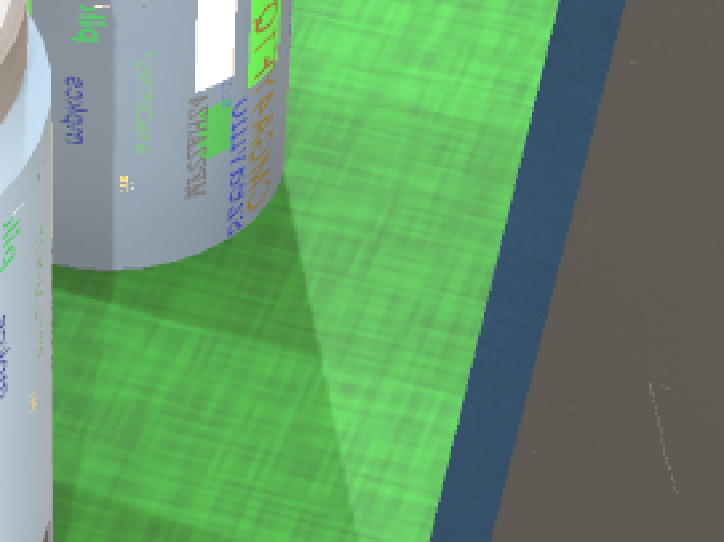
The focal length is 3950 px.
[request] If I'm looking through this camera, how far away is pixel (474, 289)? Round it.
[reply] Looks like 28 inches.
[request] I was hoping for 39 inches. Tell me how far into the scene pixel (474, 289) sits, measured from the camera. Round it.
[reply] About 28 inches from the camera.
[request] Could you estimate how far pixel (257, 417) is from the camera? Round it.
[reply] Approximately 27 inches.
